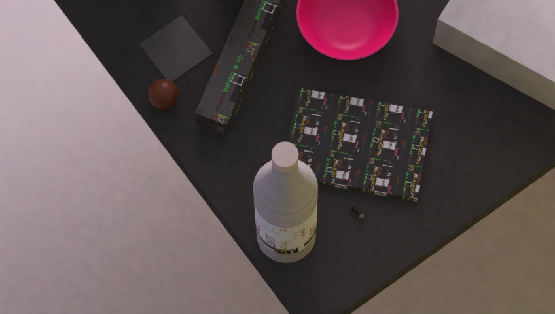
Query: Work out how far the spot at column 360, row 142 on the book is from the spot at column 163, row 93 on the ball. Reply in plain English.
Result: Estimated: 0.26 metres.
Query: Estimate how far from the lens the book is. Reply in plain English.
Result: That's 2.12 metres.
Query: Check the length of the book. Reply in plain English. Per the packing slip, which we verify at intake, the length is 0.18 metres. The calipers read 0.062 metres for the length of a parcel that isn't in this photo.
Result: Based on your figure, 0.18 metres.
